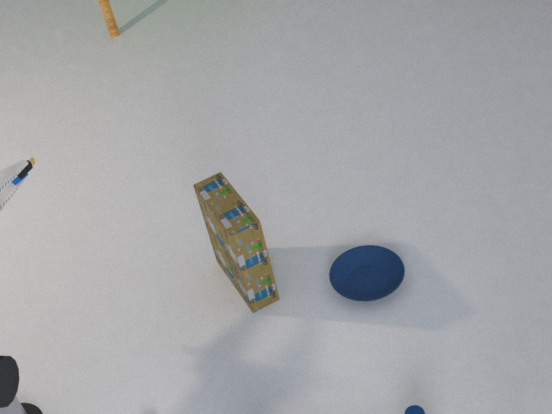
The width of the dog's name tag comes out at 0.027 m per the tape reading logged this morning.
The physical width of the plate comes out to 0.14 m.
